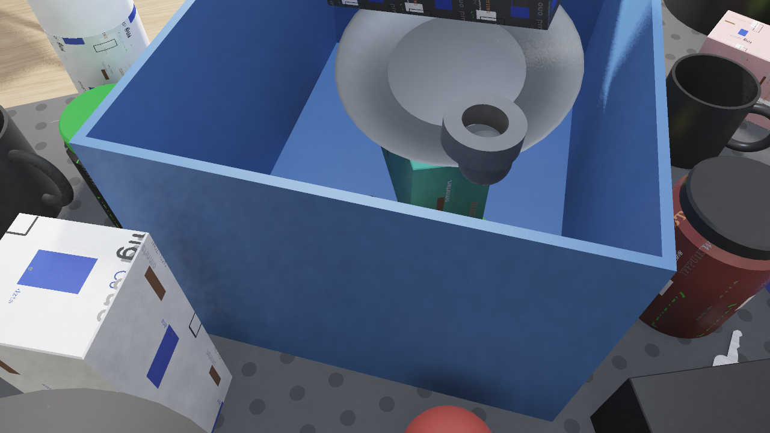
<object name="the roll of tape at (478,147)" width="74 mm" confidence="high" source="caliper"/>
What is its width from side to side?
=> 74 mm
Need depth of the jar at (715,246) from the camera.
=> ~507 mm
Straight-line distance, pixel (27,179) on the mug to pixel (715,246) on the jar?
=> ~739 mm
